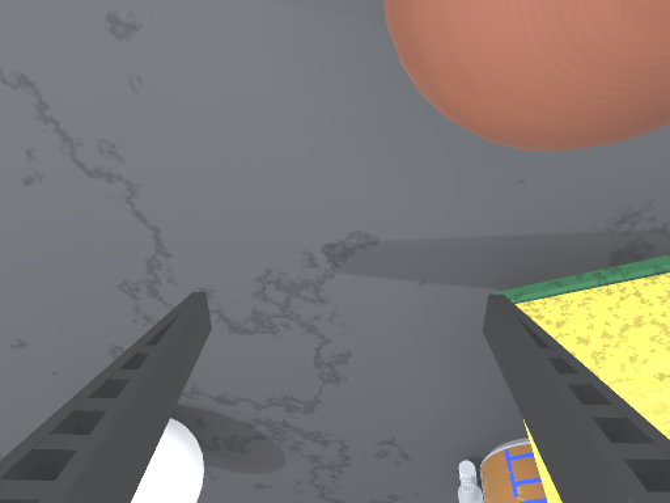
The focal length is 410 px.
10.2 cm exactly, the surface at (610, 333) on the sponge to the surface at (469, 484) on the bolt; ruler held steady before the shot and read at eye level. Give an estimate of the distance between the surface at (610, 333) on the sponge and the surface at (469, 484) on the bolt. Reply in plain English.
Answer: It comes to 10.2 cm.
